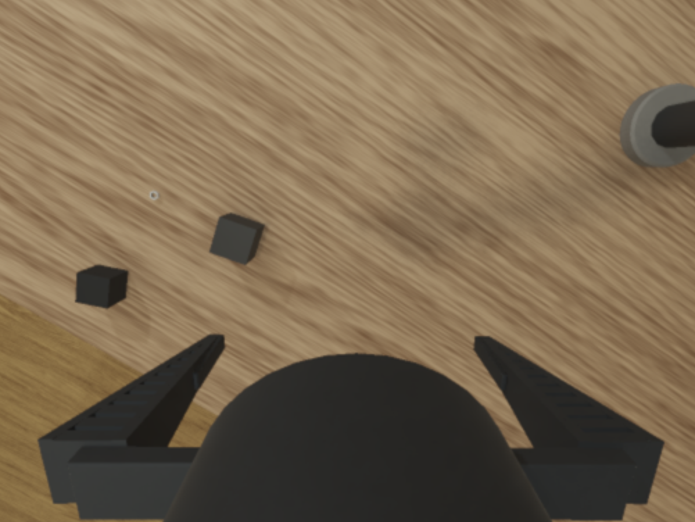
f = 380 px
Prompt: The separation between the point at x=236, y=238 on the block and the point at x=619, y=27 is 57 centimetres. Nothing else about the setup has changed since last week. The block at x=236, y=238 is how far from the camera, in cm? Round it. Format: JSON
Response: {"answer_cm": 50}

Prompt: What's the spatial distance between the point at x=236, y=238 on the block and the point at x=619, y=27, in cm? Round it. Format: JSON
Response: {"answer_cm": 57}

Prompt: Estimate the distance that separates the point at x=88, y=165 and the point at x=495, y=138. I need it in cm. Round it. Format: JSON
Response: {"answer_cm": 57}

